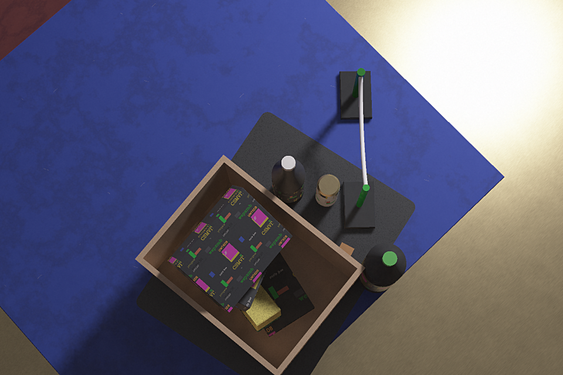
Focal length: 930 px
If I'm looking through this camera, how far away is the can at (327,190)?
approximately 2.14 meters
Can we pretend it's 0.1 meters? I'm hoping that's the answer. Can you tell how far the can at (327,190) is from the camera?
approximately 2.14 meters
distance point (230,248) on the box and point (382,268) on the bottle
approximately 0.32 meters
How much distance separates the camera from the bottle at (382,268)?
approximately 1.96 meters
